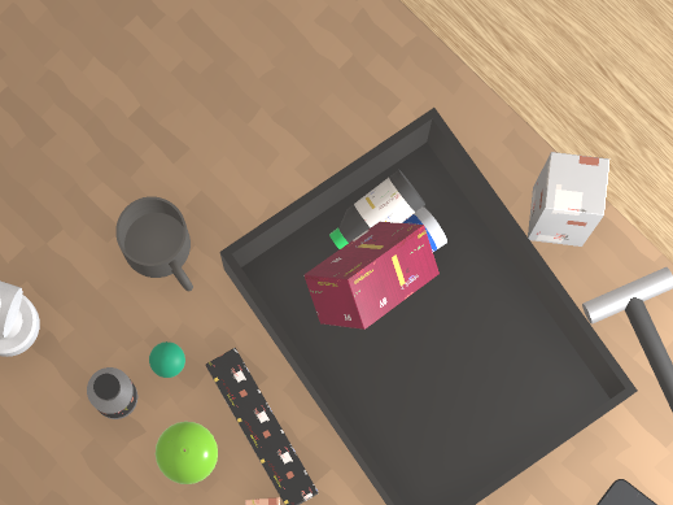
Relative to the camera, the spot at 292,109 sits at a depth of 2.51 m.
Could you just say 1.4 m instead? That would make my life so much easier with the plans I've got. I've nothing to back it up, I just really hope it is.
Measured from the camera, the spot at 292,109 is 2.51 m away.
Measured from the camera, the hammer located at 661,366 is 2.43 m away.
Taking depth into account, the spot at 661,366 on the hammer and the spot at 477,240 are 0.26 m apart.
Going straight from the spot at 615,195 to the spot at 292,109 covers 0.88 m.
